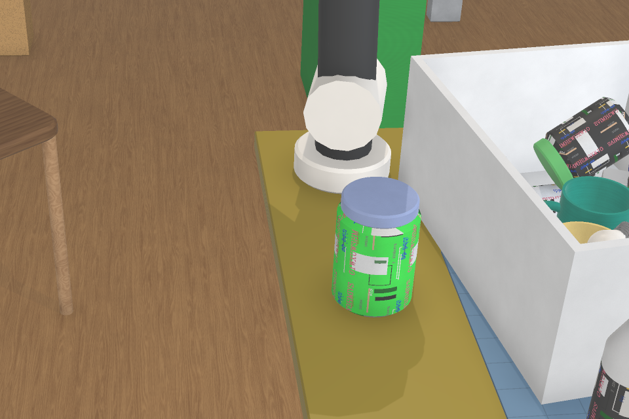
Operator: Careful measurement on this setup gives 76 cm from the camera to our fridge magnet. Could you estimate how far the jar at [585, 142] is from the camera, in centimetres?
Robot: 111 cm or so.
